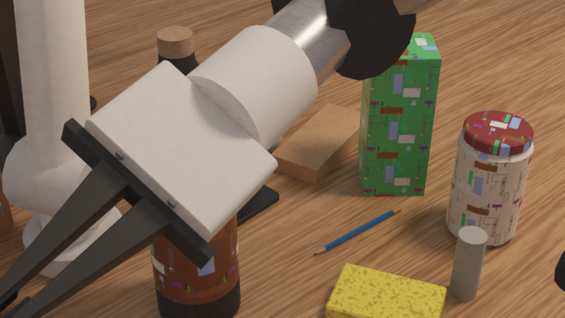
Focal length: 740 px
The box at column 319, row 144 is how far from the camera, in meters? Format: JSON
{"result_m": 1.002}
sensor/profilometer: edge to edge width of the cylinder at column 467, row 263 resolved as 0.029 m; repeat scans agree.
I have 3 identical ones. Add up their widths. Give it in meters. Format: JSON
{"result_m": 0.087}
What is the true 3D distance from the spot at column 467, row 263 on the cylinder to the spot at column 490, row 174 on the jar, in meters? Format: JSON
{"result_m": 0.104}
